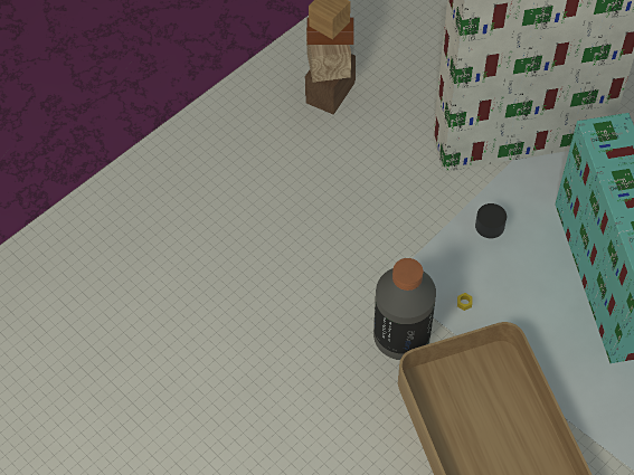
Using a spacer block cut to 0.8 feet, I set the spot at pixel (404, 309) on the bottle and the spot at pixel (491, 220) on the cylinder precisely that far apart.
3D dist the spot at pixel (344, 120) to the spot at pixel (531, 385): 1.6 feet
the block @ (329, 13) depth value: 5.4 feet
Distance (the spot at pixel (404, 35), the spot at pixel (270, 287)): 1.6 feet
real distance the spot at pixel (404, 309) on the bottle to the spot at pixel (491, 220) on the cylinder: 0.8 feet
